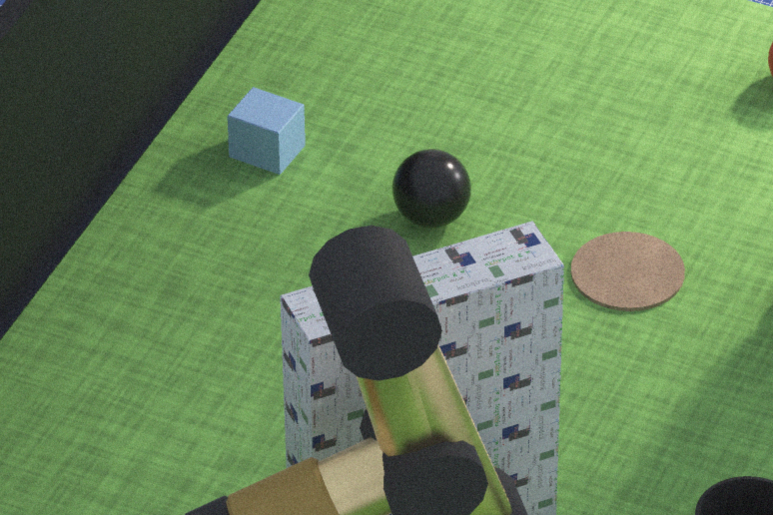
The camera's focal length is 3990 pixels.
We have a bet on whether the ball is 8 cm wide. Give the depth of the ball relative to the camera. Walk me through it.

Real span: about 6.5 cm
Edge pixels: (392, 188), (470, 188)
Span in the image = 470 - 392 = 78 px
Depth = focal length * real span / span in the image = 3990 * 6.5 / 78 = 332.5 cm
